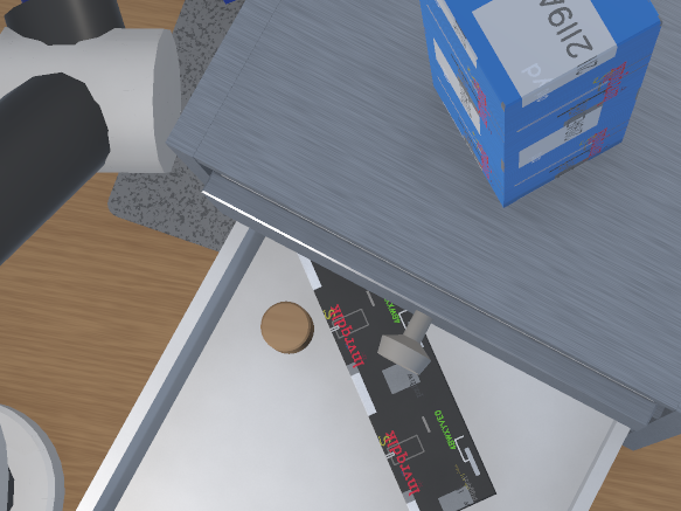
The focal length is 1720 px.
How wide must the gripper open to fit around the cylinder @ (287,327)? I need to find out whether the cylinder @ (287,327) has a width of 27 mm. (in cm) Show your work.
Distance from the camera ≈ 96.6 cm
Edges: (265, 311), (308, 343)
Apparent span = √((308 − 265)² + (343 − 311)²) = 54 px
Physical span = distance from the camera × apparent span ÷ focal length = 96.6 × 54 ÷ 1720 = 3.0 cm
